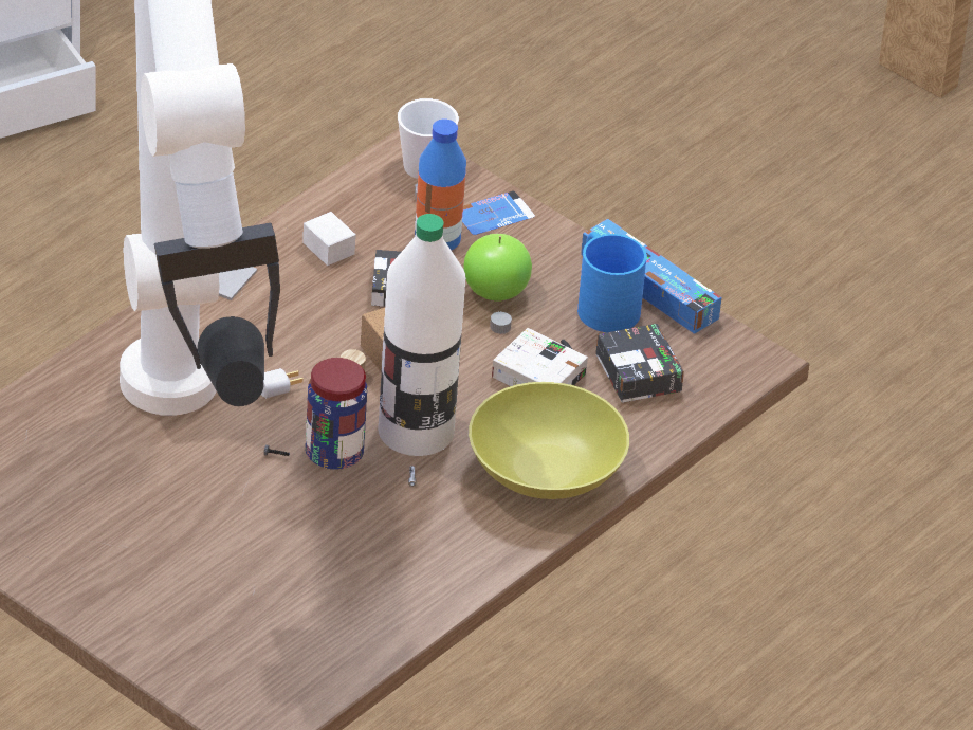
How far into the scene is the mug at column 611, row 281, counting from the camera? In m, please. Around 5.7 metres
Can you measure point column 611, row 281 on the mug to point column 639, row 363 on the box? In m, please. Around 0.11 metres
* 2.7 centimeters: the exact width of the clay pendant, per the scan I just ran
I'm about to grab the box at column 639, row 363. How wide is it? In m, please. Around 0.08 metres
